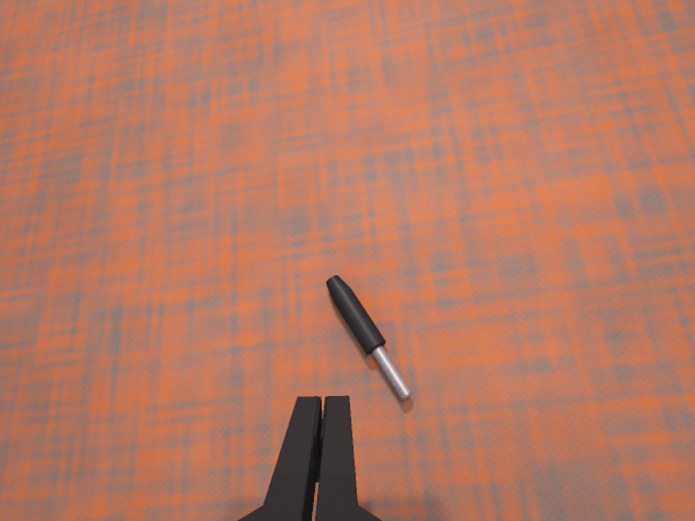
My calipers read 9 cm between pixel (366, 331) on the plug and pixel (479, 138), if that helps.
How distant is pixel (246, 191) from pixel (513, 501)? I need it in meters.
around 0.15 m
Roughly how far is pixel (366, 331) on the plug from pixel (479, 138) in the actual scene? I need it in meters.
0.09 m
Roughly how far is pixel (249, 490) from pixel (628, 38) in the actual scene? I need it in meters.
around 0.224 m
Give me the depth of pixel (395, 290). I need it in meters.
around 0.171 m
